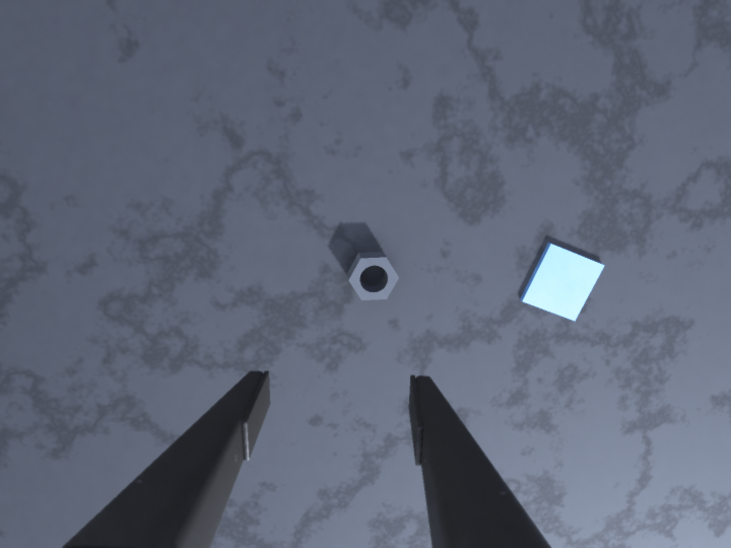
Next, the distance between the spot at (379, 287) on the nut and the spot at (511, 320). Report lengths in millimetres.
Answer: About 115 millimeters.
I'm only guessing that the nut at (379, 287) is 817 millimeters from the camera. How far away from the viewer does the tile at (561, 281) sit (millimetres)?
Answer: About 374 millimeters.
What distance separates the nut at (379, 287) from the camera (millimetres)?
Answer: About 354 millimeters.
